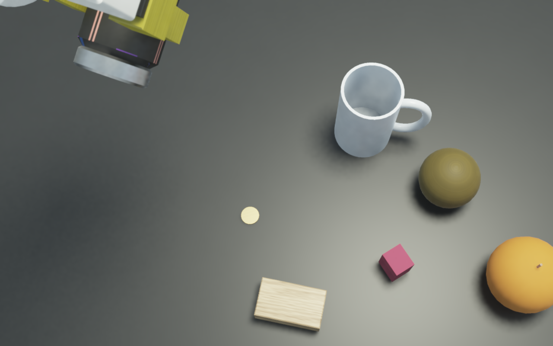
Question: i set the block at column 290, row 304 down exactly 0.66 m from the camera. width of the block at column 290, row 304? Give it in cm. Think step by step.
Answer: Depth ≈ 66.0 cm (from the question)
Opposite edges: (286, 324), (294, 284)
Apparent span = √((294 − 286)² + (324 − 284)²) = 41 px
Focal length ≈ 690 px
True span = depth × apparent span ÷ focal length = 66.0 × 41 ÷ 690 = 3.9 cm
